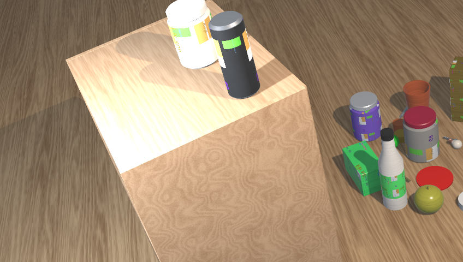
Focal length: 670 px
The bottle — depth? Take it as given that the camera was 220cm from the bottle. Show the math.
Distance ≈ 220.0 cm (from the question)
There's nothing to calculate: the depth is 220.0 cm.
